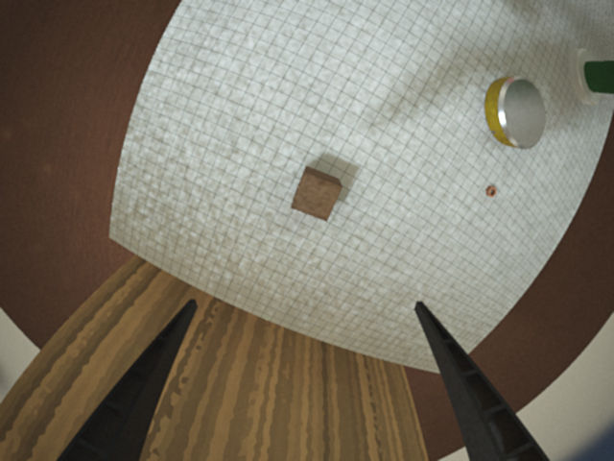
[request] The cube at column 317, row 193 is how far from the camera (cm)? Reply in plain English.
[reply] Measured from the camera, the cube at column 317, row 193 is 22.8 centimeters away.
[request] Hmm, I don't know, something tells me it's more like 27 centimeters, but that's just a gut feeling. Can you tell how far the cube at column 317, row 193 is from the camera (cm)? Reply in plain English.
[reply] The cube at column 317, row 193 has a depth from the camera of 22.8 centimeters.
